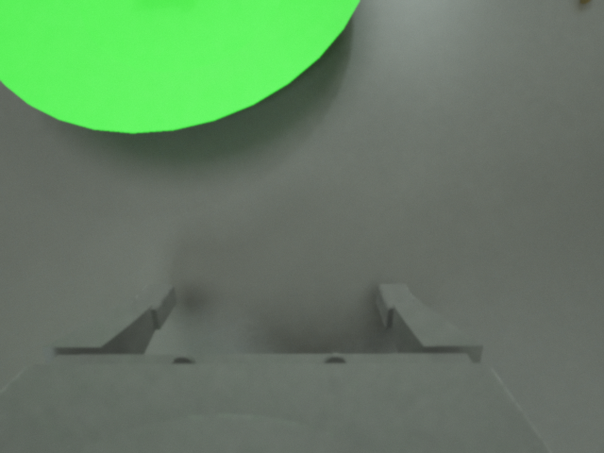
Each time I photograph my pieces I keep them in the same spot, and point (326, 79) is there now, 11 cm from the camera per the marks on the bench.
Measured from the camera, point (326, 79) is 11 cm away.
